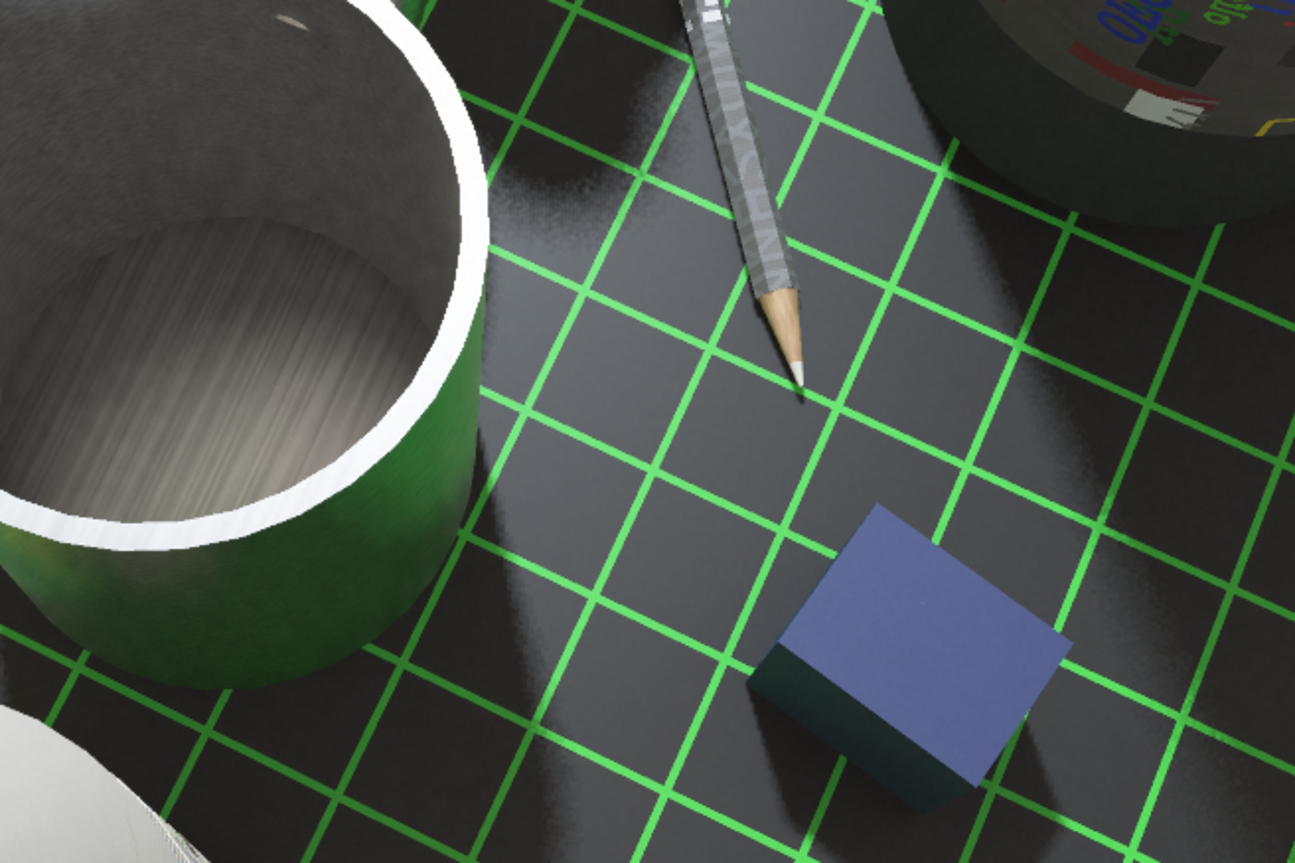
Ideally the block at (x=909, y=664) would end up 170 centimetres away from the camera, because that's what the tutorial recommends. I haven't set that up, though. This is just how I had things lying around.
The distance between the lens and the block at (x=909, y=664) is 32.4 centimetres.
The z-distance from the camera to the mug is 37.5 centimetres.
